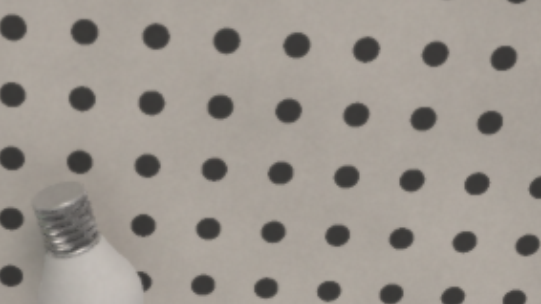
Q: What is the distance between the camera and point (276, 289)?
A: 23.5 cm
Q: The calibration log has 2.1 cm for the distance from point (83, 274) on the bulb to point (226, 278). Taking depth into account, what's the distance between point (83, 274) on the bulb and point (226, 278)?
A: 2.1 cm
